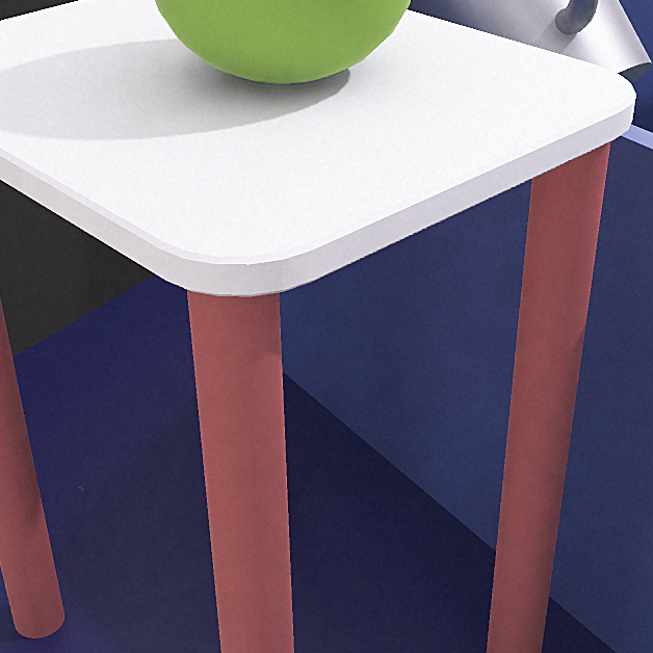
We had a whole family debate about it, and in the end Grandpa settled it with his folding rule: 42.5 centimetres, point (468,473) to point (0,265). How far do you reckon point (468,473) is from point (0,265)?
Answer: 42.5 centimetres.
